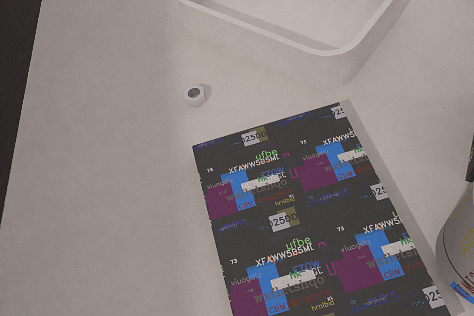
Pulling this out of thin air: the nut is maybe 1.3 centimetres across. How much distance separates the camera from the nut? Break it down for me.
Actual size: about 1.9 cm
Endpoints: (185, 97), (205, 94)
Size in the image = sqrt((205 - 185)^2 + (97 - 94)^2) = 20 px
Focal length: about 420 px
Distance from the camera = focal length * actual size / size in the image = 420 * 1.9 / 20 = 39.9 cm
